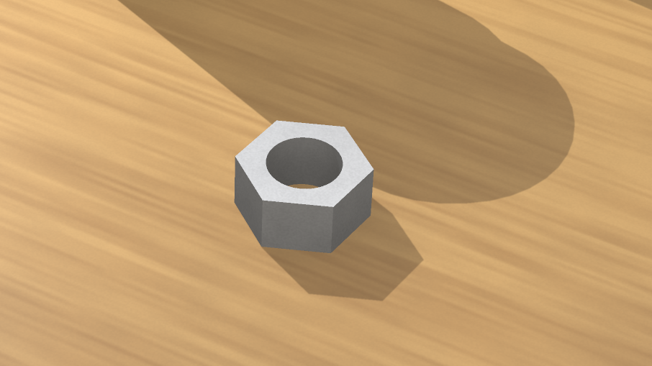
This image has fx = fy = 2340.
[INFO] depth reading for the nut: 73 cm.
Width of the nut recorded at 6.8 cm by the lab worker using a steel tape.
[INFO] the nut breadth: 6.8 cm.
